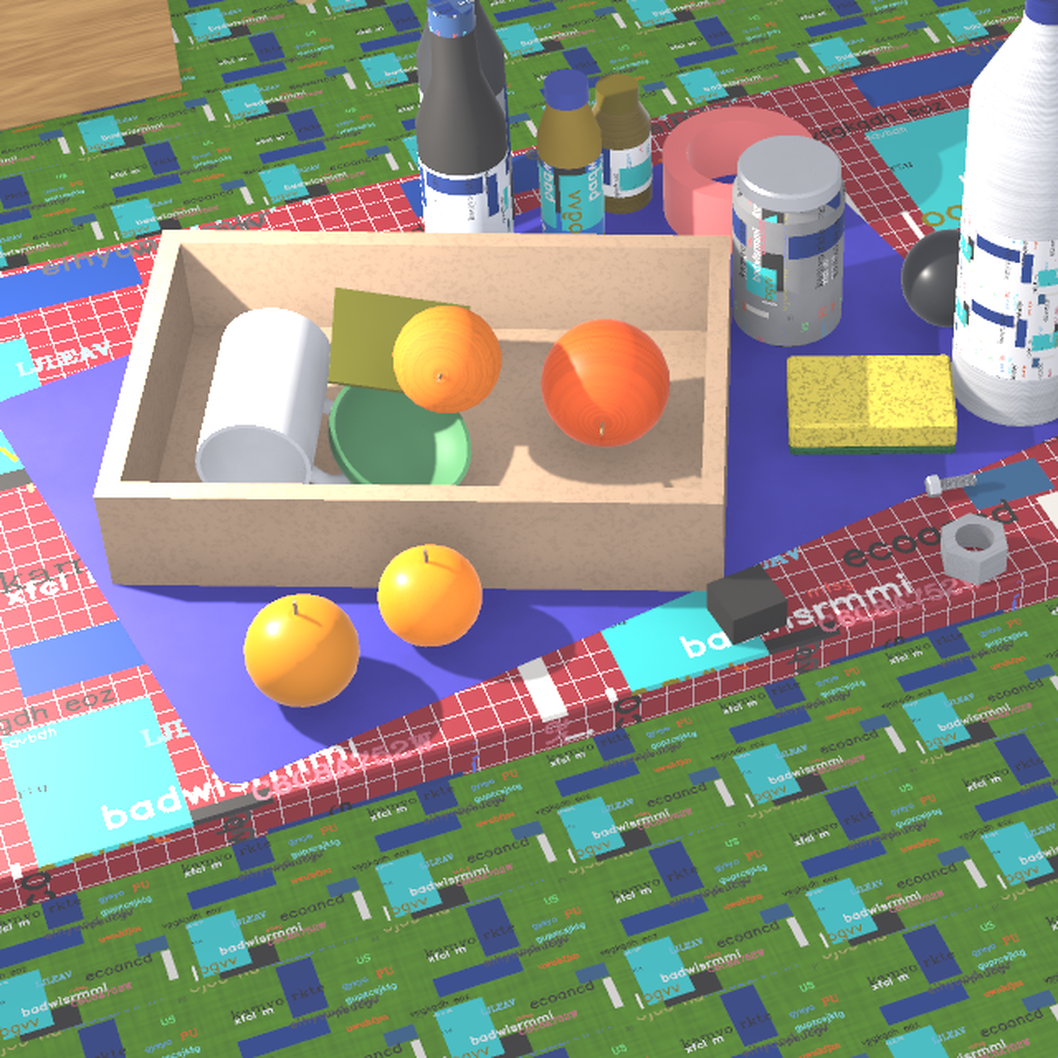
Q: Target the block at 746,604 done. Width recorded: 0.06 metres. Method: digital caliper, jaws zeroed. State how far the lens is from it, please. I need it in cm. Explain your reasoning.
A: Actual span ≈ 6.0 cm (given)
Edges: (713, 617), (778, 592)
Span in the image = √((778 - 713)² + (617 - 592)²) = 70 px
Focal length ≈ 2820 px
Distance from the camera = focal length × actual span / span in the image = 2820 × 6.0 / 70 = 241.7 cm
